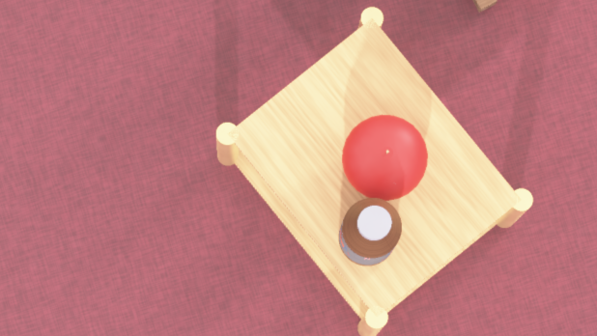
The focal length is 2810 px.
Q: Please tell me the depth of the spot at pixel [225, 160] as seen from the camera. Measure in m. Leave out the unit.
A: 2.78
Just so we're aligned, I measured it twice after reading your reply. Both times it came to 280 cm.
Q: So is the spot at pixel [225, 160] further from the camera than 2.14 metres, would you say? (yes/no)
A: Yes
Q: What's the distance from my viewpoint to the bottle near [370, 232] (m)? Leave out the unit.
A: 2.52
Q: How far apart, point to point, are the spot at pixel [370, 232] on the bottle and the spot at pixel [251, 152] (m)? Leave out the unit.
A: 0.2
